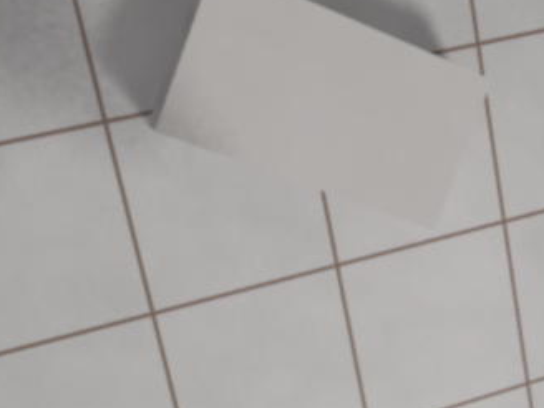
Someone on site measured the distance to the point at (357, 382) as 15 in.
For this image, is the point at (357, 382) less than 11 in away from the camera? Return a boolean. false
